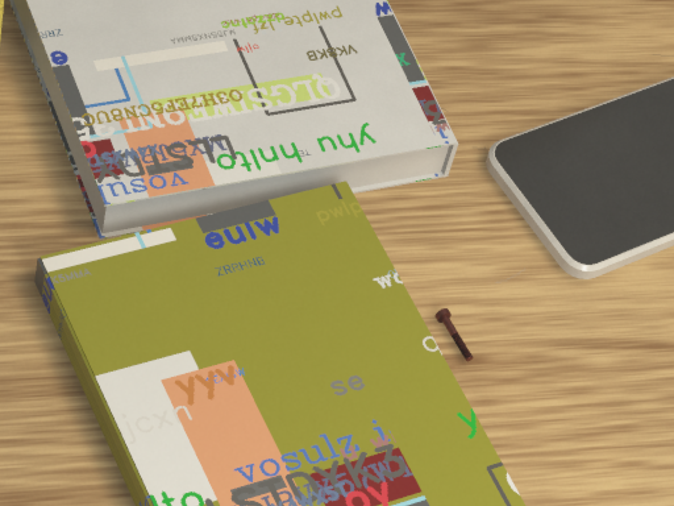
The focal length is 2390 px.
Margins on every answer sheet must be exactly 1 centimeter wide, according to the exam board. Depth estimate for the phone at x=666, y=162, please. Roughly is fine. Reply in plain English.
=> About 95 centimeters.
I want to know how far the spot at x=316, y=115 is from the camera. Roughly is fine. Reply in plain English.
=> Somewhere near 92 centimeters.
